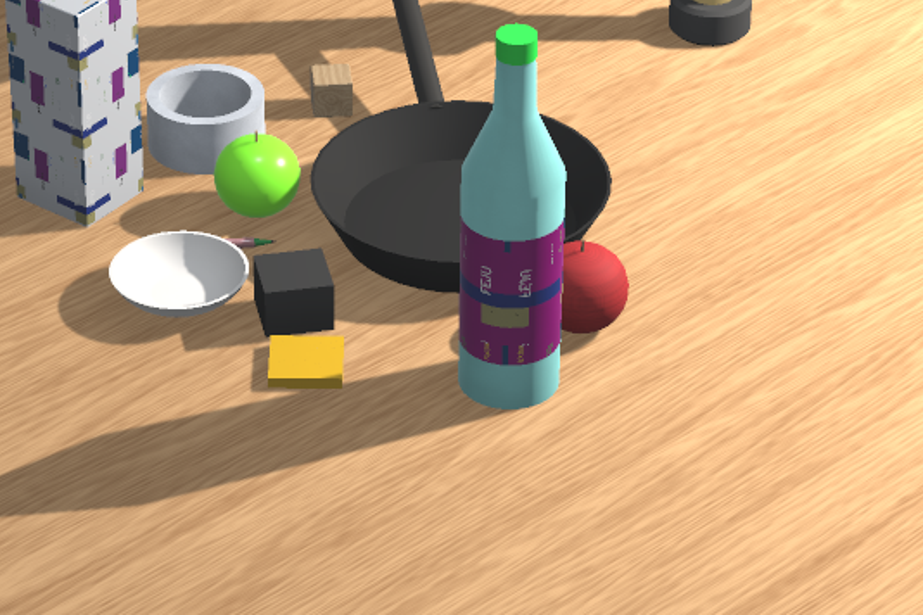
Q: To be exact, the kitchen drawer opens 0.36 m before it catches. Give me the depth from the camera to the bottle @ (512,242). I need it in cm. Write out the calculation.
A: Real size: about 7.5 cm
Edge pixels: (460, 216), (564, 217)
Apparent size = sqrt((564 - 460)^2 + (217 - 216)^2) = 104 px
Focal length: about 3650 px
Distance = focal length * real size / apparent size = 3650 * 7.5 / 104 = 263.2 cm
